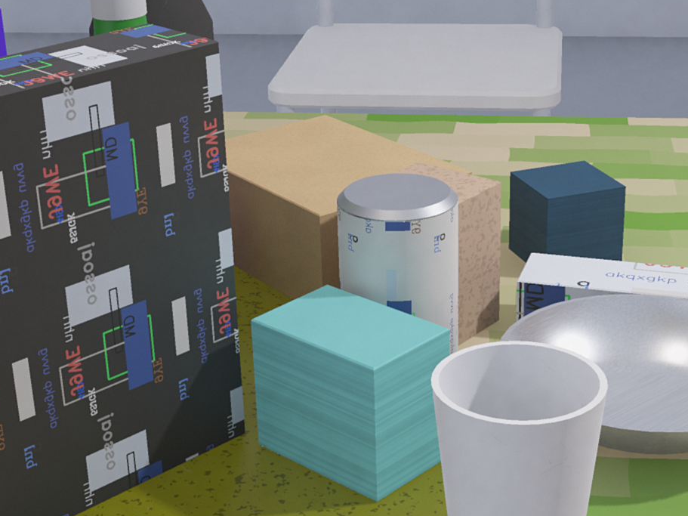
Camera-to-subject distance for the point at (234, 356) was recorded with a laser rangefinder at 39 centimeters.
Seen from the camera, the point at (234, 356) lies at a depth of 39 centimeters.
